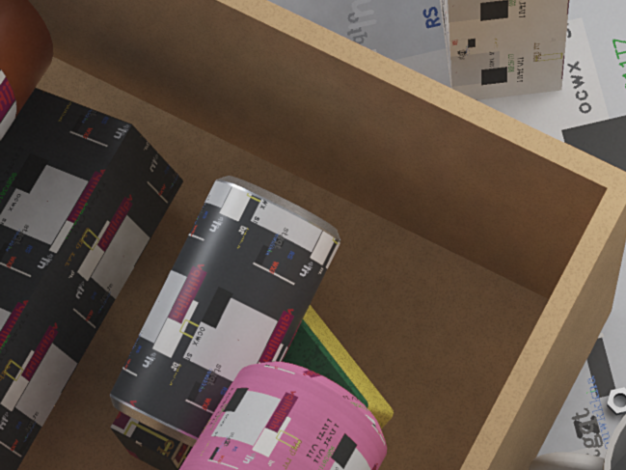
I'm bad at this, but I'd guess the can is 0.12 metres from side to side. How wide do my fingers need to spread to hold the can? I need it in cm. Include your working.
Depth ≈ 96.2 cm
Opposite edges: (163, 286), (287, 347)
Apparent size = √((287 − 163)² + (347 − 286)²) = 138 px
Focal length ≈ 2050 px
True size = depth × apparent size ÷ focal length = 96.2 × 138 ÷ 2050 = 6.5 cm
